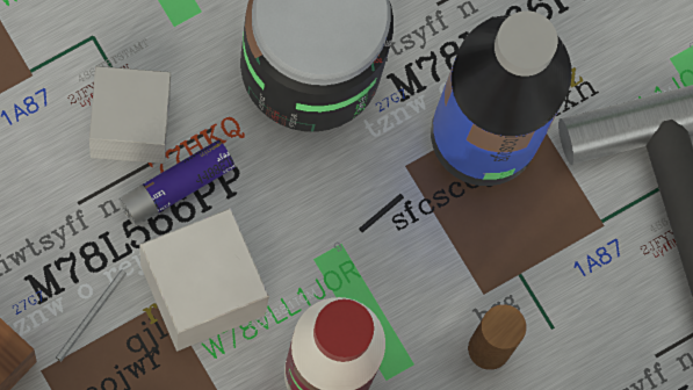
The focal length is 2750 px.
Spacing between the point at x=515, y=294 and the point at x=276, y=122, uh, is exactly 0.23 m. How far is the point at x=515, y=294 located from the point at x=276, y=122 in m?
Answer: 0.23 m.
